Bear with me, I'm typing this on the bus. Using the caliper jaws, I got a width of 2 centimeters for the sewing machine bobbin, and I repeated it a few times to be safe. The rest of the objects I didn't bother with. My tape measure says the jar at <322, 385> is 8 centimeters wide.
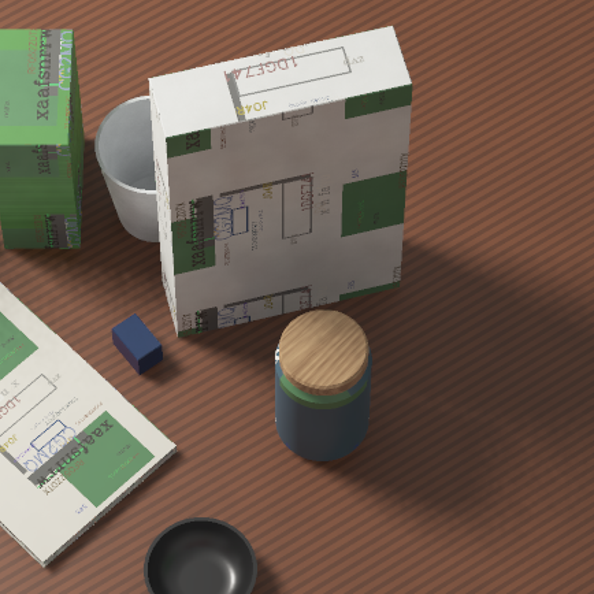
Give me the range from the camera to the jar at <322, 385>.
266 centimeters from the camera.
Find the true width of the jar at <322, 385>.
The stated value is 8 centimeters.
